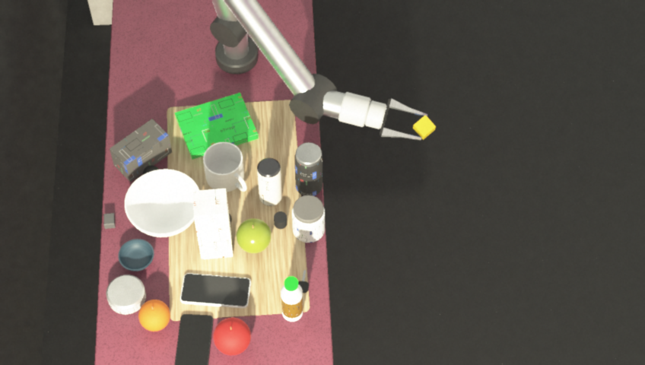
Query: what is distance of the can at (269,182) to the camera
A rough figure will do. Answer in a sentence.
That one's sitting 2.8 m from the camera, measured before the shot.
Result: It's 2.8 m, as stated.
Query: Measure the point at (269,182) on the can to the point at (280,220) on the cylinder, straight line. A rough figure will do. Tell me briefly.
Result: 0.1 m
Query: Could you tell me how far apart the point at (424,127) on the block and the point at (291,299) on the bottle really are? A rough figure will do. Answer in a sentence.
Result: I get 0.5 m.
